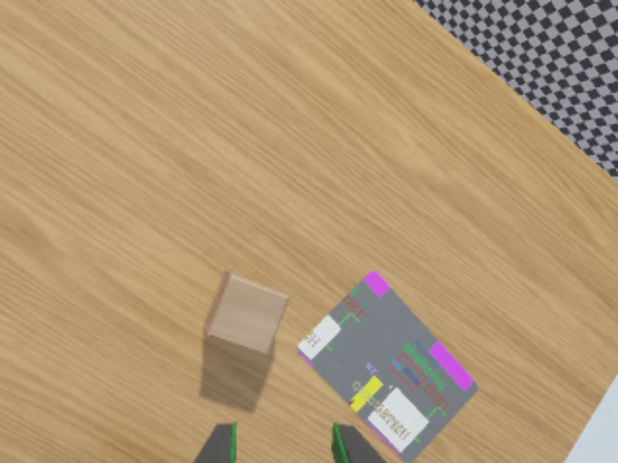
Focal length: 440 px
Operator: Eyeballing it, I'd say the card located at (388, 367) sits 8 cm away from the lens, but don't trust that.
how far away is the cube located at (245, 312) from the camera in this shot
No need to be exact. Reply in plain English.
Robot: Its depth is about 17 cm.
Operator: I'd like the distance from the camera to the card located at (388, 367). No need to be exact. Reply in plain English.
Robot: 22 cm or so.
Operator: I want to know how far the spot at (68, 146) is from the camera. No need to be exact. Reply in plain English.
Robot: I'd say 18 cm.
